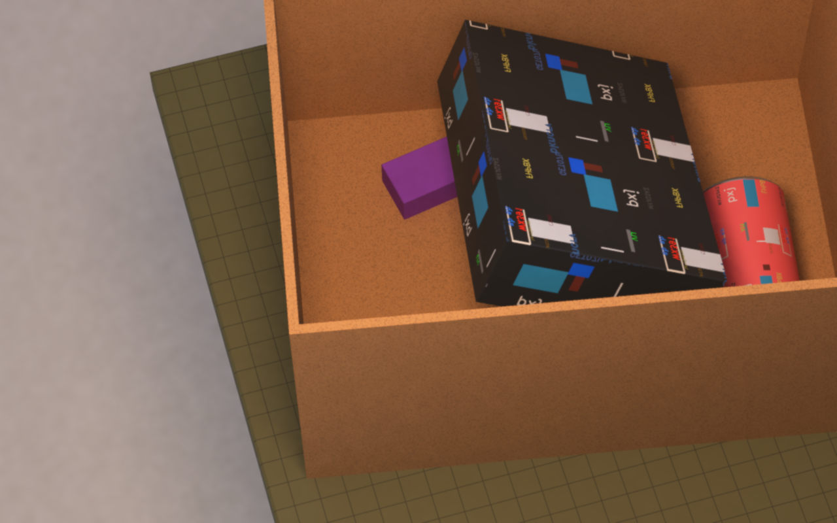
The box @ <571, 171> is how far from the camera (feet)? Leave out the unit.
5.9
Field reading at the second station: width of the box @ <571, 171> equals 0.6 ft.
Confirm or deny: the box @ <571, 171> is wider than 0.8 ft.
nope
